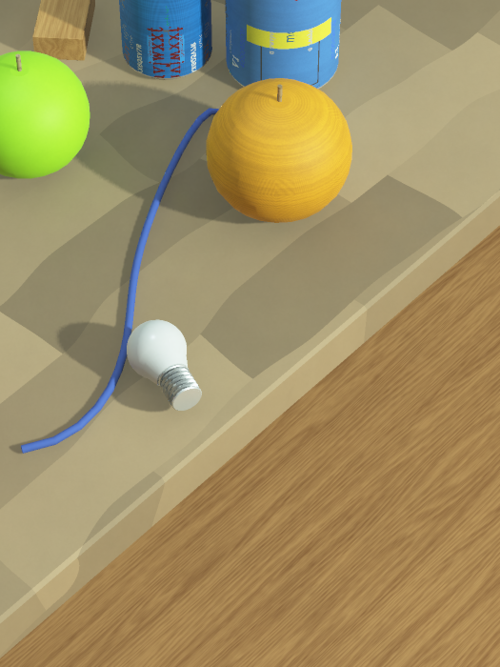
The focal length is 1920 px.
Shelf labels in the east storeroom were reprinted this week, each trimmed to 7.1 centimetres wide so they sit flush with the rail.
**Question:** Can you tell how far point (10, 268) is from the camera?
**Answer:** 102.5 centimetres.

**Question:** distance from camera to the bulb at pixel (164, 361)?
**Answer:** 95 centimetres.

